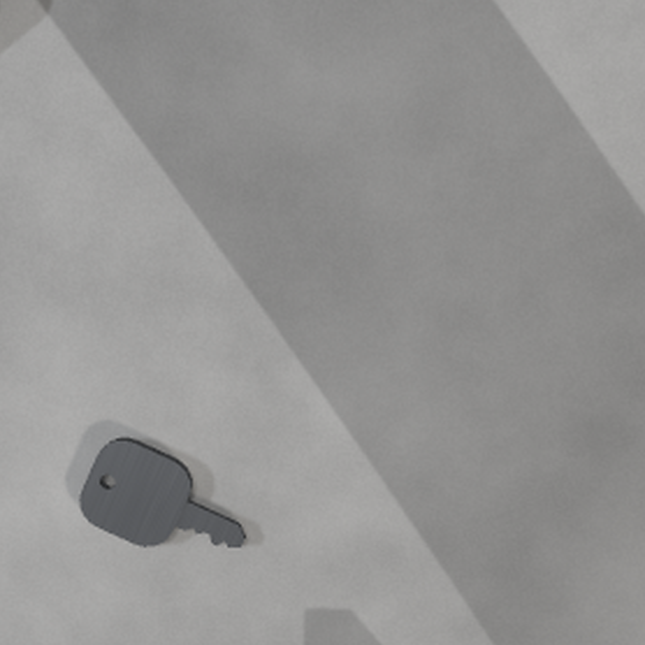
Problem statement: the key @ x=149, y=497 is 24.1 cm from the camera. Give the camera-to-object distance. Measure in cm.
24.1
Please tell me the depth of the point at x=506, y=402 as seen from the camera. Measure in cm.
23.4
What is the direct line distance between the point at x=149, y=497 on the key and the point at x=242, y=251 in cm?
6.8
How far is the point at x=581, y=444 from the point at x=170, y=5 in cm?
14.6
